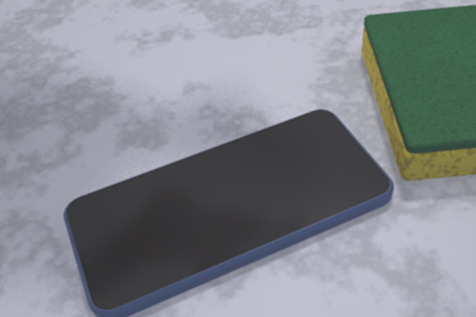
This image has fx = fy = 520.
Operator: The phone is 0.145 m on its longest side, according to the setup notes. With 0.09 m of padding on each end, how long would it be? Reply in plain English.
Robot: That comes to 0.325 m.
